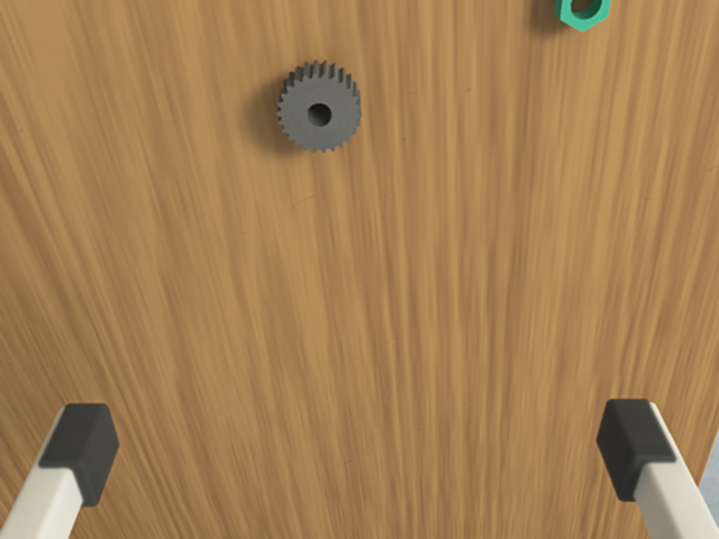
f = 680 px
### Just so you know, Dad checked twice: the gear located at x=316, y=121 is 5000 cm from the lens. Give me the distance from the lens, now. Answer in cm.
About 24.5 cm, going by the photo. Is 5000 cm a typo?

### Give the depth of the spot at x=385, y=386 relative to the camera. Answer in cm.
About 34 cm.

